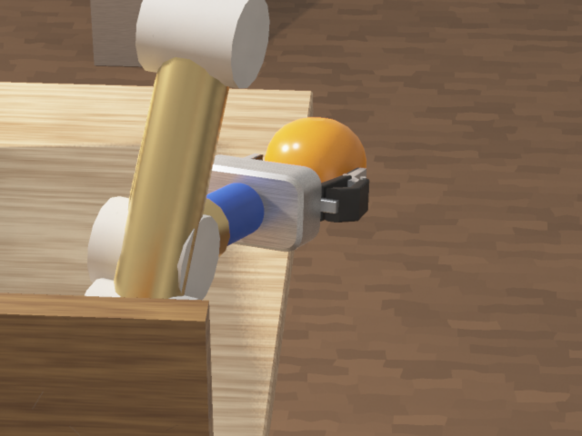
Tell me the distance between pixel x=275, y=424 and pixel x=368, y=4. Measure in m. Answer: 1.41 meters
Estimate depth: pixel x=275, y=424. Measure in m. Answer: 3.24 meters
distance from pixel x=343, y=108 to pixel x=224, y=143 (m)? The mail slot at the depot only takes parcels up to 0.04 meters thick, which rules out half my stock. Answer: 1.95 meters
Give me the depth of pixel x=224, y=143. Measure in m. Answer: 2.13 meters
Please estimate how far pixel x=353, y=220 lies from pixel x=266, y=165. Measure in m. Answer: 0.08 meters
